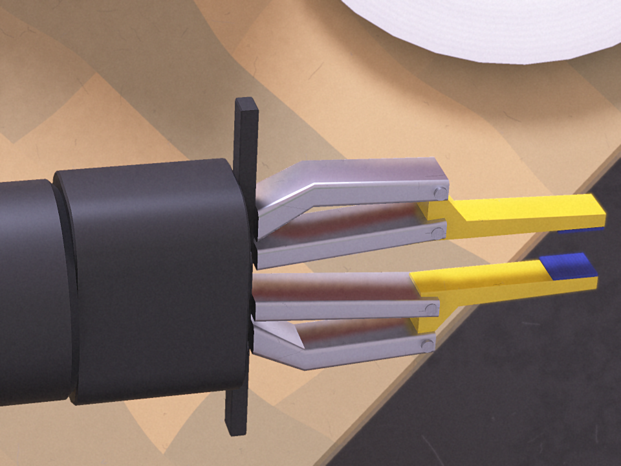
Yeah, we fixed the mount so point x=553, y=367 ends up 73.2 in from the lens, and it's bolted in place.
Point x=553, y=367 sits 73.2 in from the camera.
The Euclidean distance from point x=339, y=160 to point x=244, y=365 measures 3.5 in.
